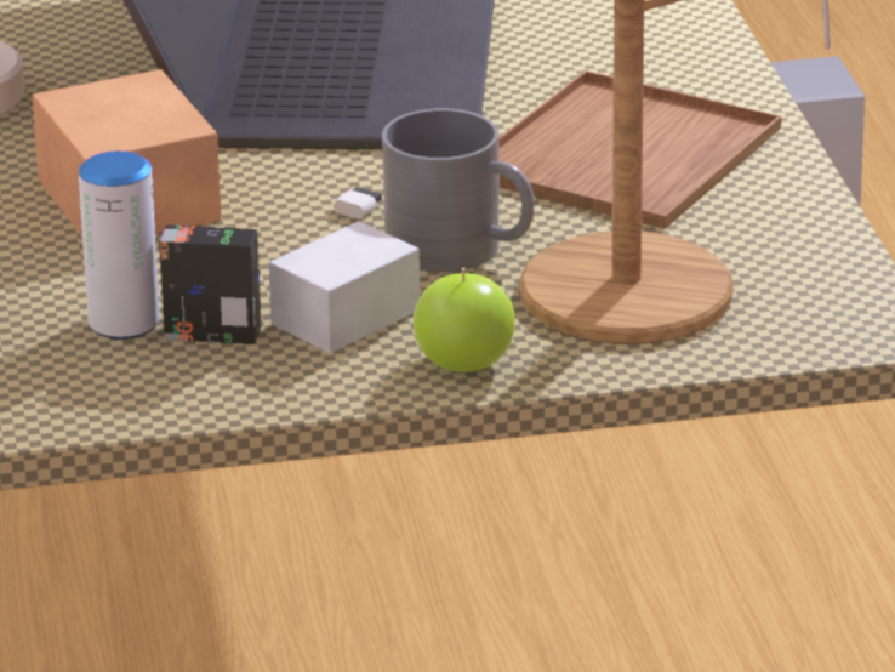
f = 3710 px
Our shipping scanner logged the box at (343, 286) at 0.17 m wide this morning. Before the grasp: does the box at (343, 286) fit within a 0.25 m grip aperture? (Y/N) Y
